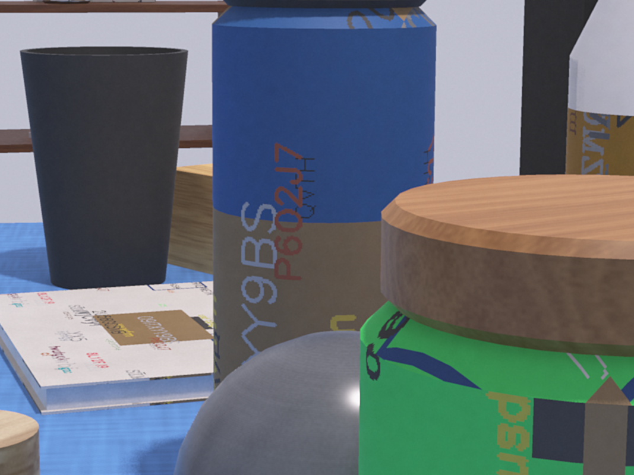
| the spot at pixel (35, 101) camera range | 69.9 centimeters |
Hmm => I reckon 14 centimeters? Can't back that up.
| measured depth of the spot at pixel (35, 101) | 69.9 centimeters |
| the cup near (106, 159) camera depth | 69.2 centimeters |
